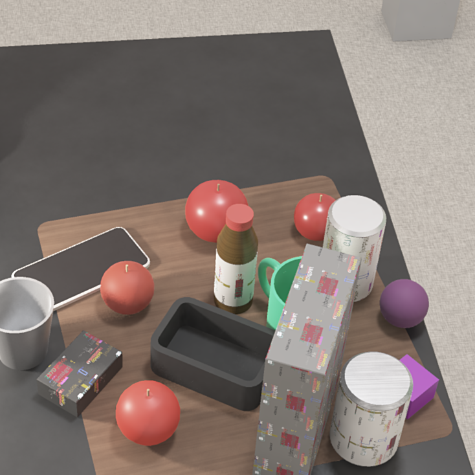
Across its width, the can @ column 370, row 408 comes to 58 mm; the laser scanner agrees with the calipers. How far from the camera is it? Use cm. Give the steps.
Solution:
Physical size ≈ 5.8 cm, as given
Endpoints: (336, 400), (405, 417)
Apparent size = sqrt((405 - 336)^2 + (417 - 400)^2) = 71 px
Focal length ≈ 1210 px
Distance = focal length * physical size / apparent size = 1210 * 5.8 / 71 = 98.8 cm
